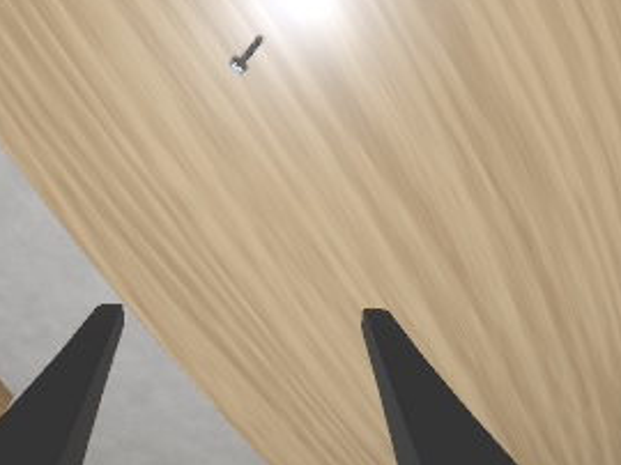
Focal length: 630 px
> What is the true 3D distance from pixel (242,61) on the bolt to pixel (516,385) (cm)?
about 36.6 cm
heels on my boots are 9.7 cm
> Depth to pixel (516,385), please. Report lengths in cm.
about 53.2 cm
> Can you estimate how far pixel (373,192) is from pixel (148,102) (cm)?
about 17 cm
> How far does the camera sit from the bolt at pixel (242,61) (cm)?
about 38.9 cm
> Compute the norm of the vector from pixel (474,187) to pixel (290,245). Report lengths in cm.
about 14.2 cm
